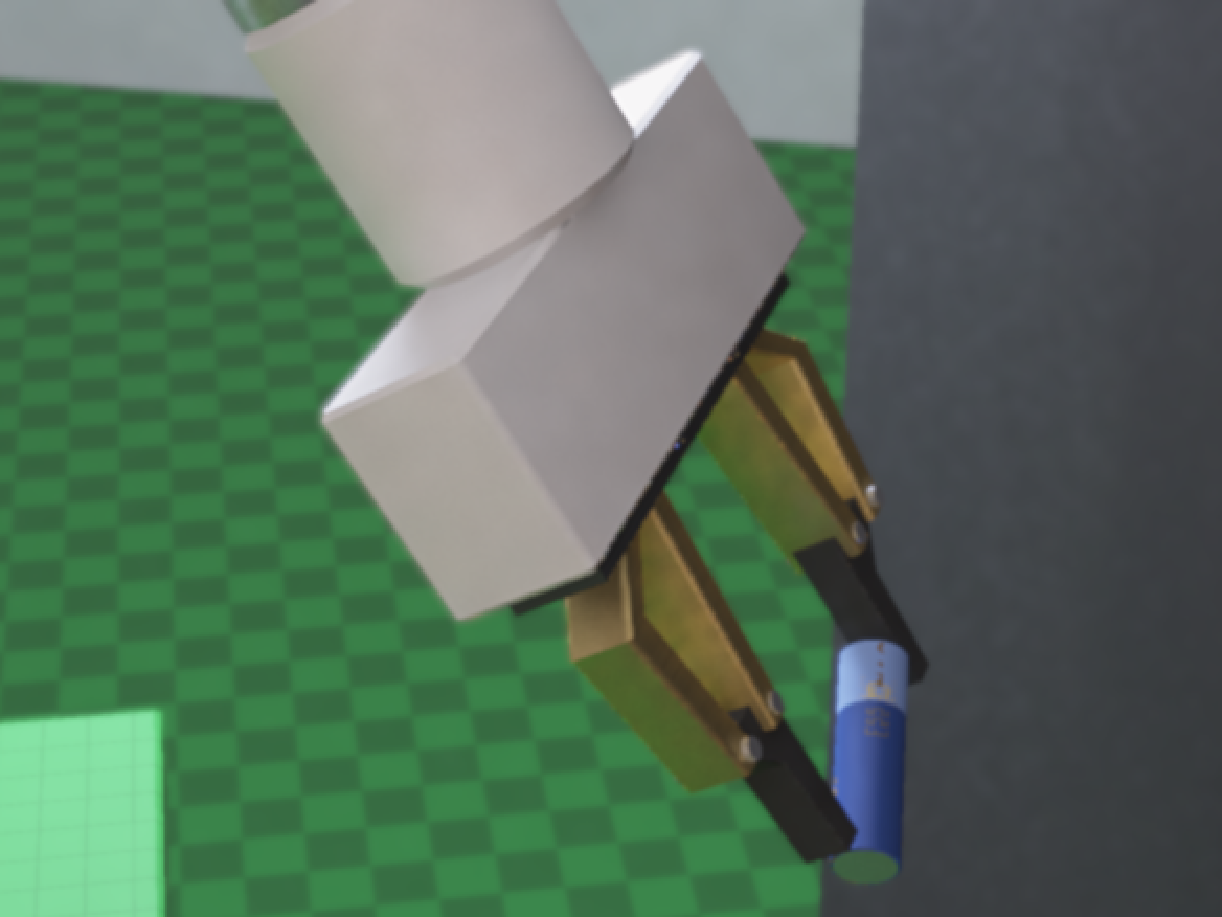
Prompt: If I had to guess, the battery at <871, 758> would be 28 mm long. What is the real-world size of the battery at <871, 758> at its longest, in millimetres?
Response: Around 51 mm.

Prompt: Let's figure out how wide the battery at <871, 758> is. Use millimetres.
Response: Around 14 mm.

